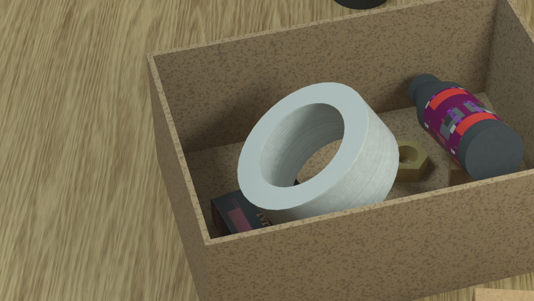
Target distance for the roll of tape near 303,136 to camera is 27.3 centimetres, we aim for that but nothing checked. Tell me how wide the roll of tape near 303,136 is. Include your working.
Depth ~ 98.0 cm
Edge pixels: (237, 167), (391, 133)
Size in pixels = sqrt((391 - 237)**2 + (167 - 133)**2) = 158 px
Focal length ~ 1290 px
Actual size = depth * size in pixels / focal length = 98.0 * 158 / 1290 = 12.0 cm
